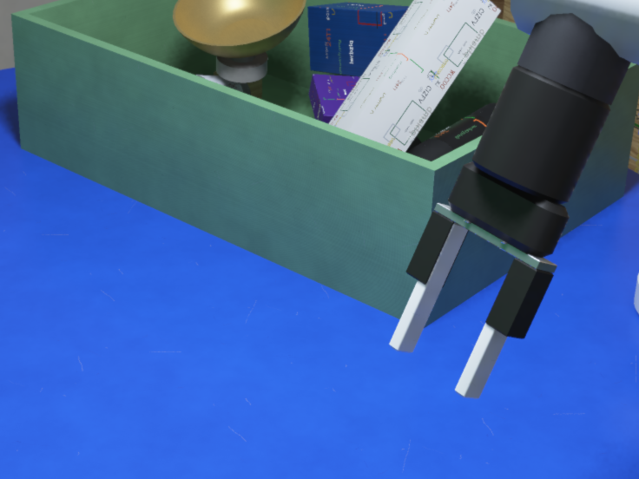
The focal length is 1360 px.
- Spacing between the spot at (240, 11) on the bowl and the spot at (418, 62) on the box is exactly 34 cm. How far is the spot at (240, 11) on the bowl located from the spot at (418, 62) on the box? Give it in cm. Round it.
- 34 cm.
